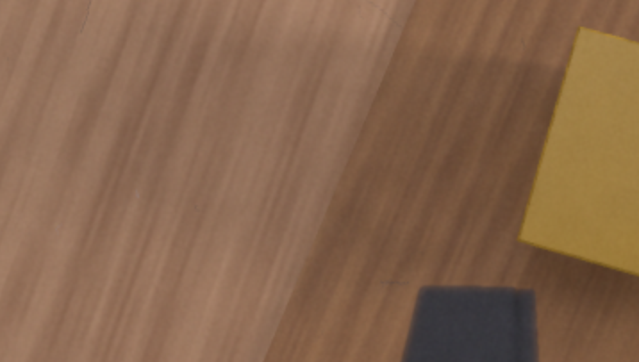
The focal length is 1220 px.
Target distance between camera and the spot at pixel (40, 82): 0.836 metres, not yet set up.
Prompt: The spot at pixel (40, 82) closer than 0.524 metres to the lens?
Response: yes

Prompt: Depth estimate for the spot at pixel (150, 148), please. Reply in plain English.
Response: The depth is 0.286 metres.

